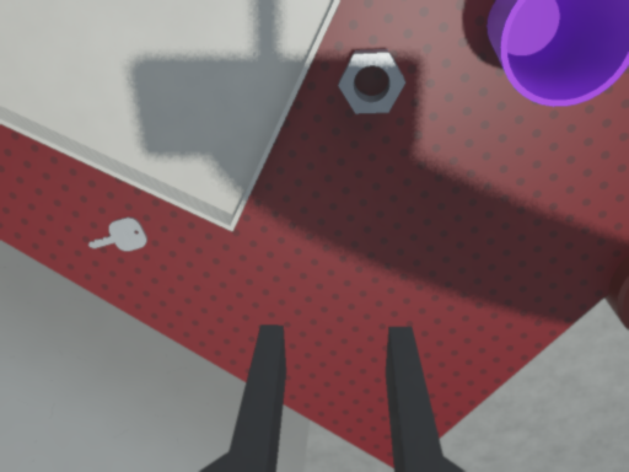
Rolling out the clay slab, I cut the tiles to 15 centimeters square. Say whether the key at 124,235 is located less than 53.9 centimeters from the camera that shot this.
yes
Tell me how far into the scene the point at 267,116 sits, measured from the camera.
40.1 centimeters
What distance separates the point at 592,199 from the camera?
41.1 centimeters
